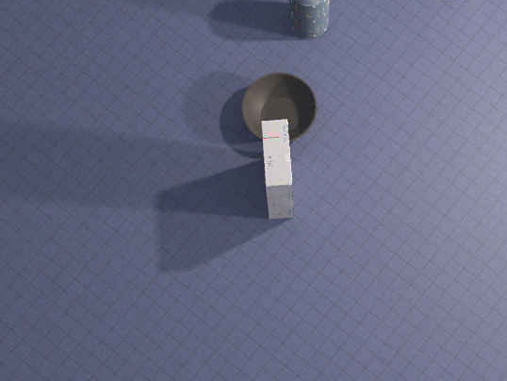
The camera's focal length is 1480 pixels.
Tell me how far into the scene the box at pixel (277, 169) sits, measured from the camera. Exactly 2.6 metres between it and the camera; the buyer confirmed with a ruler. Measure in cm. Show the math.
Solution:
Distance = 260.0 cm (given)
No estimate is needed, so the answer is 260.0 cm.
